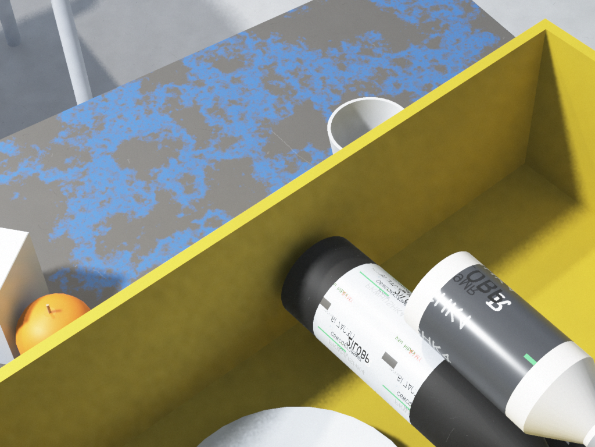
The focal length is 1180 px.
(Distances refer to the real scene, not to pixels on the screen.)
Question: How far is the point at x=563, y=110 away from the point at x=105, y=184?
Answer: Around 17.1 in.

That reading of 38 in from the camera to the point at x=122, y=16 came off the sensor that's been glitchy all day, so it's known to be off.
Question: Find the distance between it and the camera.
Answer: It's 92.6 in away.

